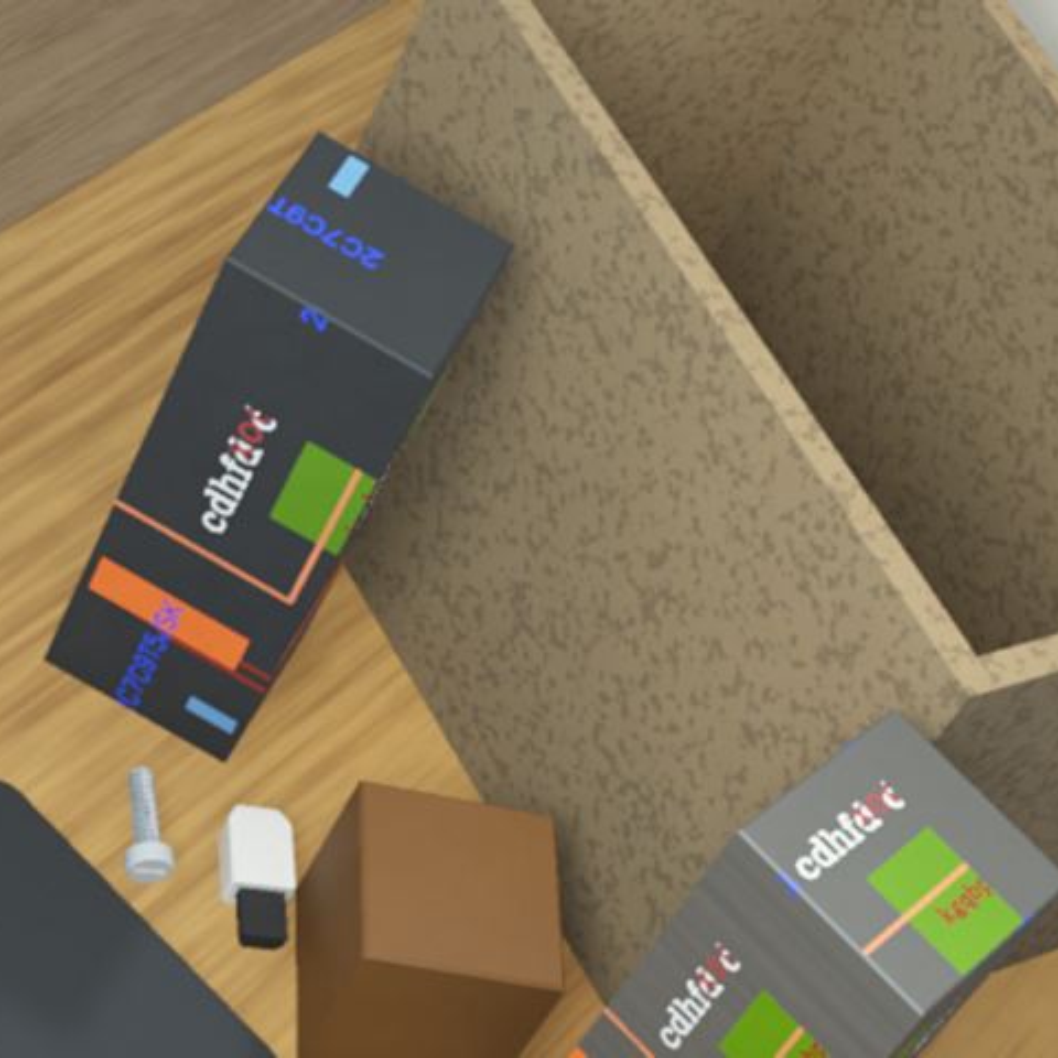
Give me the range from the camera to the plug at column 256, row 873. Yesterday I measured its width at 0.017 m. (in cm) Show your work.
Actual size ≈ 1.7 cm (from the question)
Opposite edges: (221, 877), (294, 877)
Size in the image = 294 − 221 = 73 px
Focal length ≈ 3390 px
Depth = focal length × actual size / size in the image = 3390 × 1.7 / 73 = 78.9 cm
